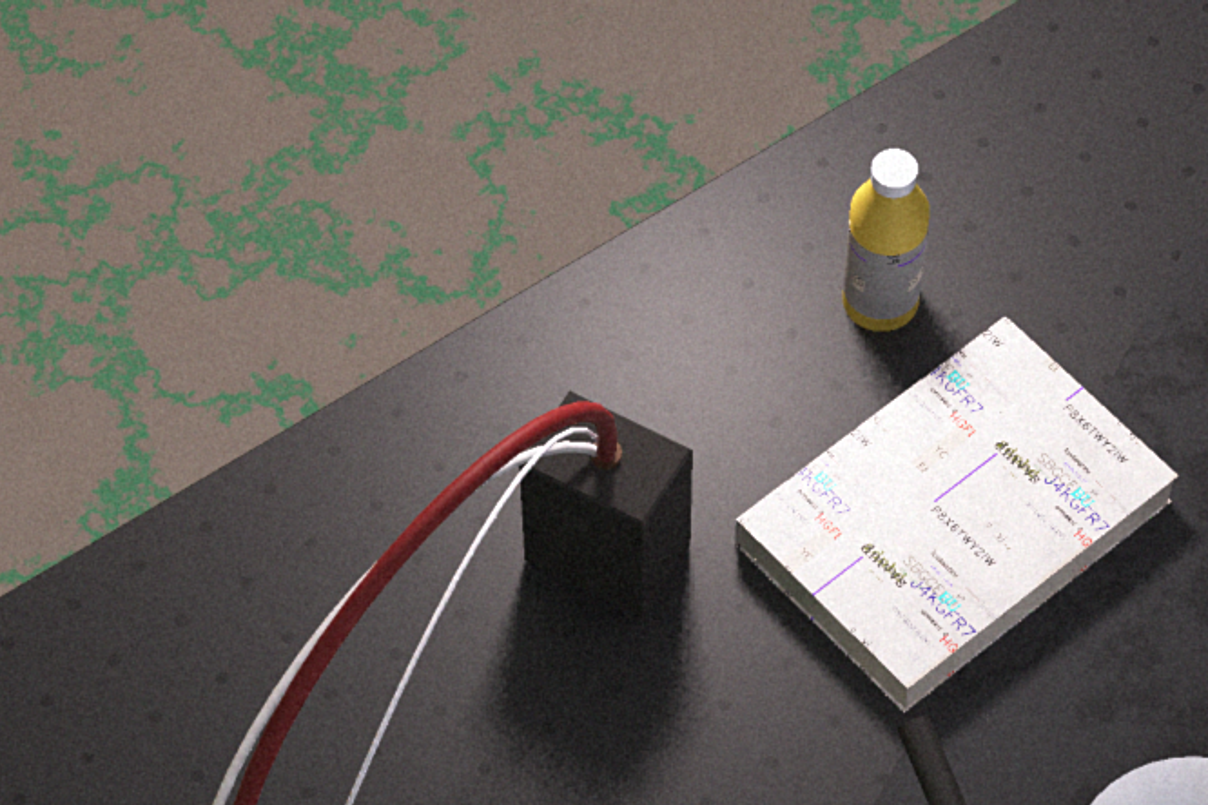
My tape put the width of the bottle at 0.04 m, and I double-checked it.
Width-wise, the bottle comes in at 0.04 m.
